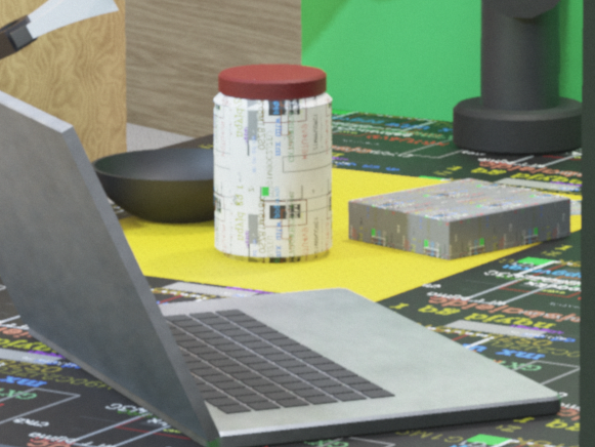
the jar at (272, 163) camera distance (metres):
2.85
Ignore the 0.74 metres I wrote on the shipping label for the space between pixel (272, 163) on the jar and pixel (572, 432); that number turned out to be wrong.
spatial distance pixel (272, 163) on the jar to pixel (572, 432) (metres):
0.52
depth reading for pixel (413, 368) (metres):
2.5
